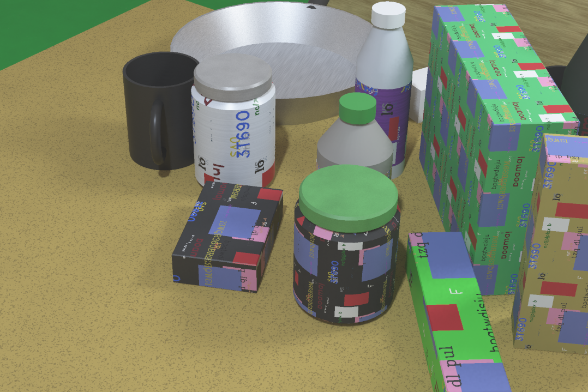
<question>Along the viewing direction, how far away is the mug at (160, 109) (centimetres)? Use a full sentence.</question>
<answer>The range from the camera to the mug at (160, 109) is 95 centimeters.</answer>
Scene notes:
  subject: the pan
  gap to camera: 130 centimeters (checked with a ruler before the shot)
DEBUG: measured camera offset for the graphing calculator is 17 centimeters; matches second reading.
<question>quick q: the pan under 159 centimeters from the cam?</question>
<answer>yes</answer>
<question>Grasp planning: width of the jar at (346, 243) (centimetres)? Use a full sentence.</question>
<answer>The jar at (346, 243) measures 8 centimeters across.</answer>
